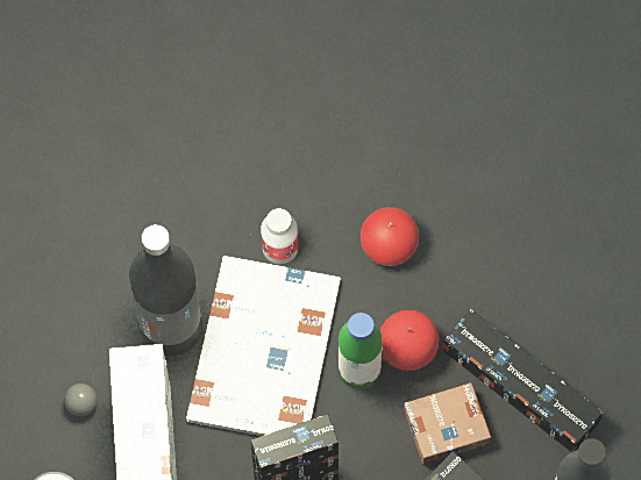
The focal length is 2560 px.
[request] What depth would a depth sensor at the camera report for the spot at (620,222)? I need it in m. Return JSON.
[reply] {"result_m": 3.2}
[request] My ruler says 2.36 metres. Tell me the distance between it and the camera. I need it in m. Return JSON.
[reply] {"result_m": 2.36}
